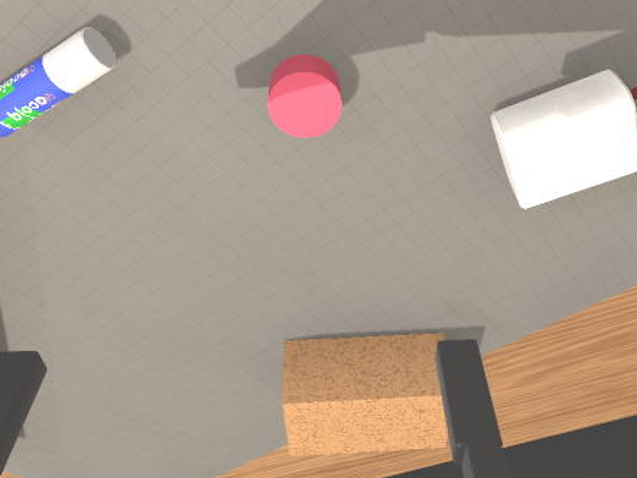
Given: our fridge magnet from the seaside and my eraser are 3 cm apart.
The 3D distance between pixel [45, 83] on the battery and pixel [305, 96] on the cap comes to 8.3 cm.
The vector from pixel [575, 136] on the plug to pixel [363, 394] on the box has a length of 15 cm.
